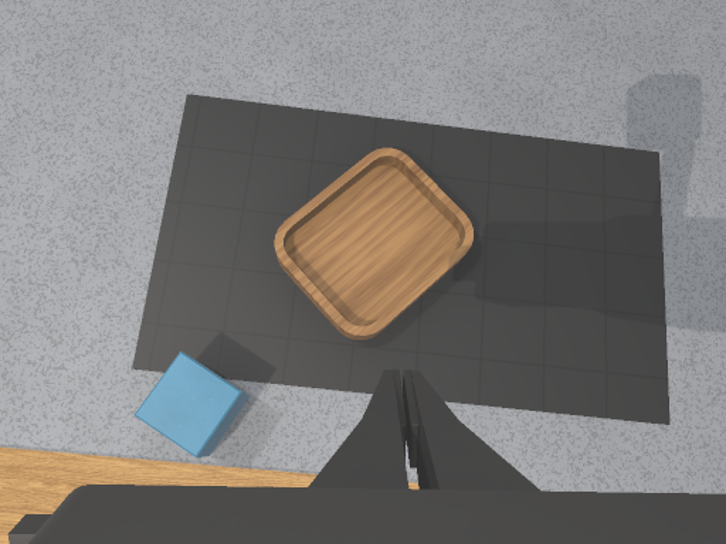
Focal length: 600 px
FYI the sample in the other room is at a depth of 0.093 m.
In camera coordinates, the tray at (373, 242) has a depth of 0.418 m.
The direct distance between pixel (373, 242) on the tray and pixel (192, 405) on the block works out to 0.162 m.
